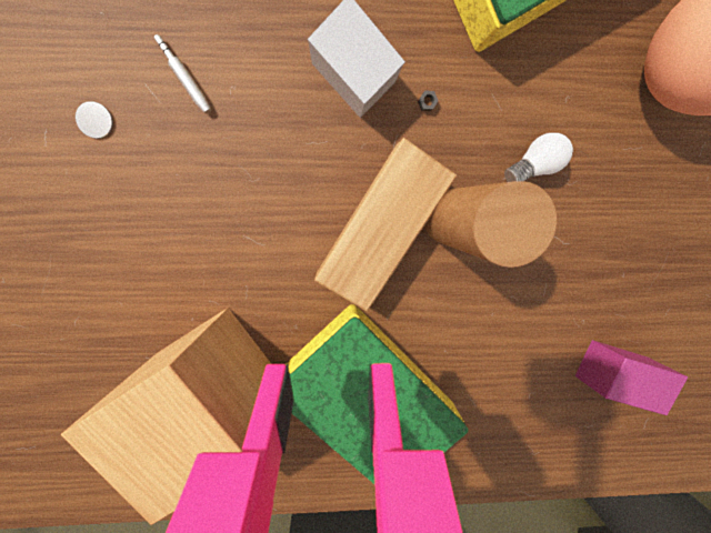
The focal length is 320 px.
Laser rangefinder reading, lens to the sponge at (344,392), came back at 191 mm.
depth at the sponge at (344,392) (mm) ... 191
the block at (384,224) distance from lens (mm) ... 178
